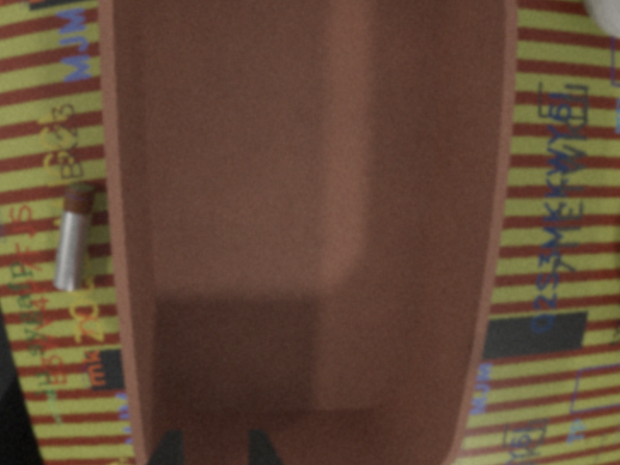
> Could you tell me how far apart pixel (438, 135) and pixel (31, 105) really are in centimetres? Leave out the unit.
19
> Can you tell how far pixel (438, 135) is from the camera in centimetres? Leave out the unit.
27.1
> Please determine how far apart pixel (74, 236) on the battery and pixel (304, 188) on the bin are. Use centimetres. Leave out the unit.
10.9
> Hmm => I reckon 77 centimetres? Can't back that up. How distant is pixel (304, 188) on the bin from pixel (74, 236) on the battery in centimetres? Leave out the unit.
10.9
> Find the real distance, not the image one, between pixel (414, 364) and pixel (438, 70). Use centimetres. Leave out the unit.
15
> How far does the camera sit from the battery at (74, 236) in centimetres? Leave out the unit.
25.4
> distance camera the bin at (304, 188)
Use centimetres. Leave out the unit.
27.4
